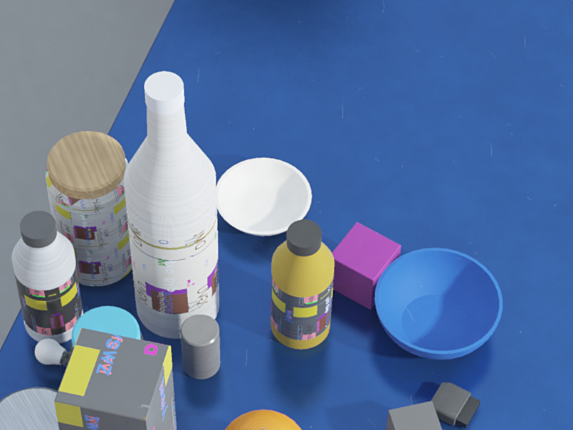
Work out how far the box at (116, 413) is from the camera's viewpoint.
about 4.1 ft
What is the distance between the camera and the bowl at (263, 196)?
about 5.3 ft
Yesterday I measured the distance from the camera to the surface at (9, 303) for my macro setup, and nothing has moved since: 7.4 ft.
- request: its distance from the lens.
7.4 ft
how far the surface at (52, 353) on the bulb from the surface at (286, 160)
about 1 ft
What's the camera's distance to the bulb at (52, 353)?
about 4.9 ft
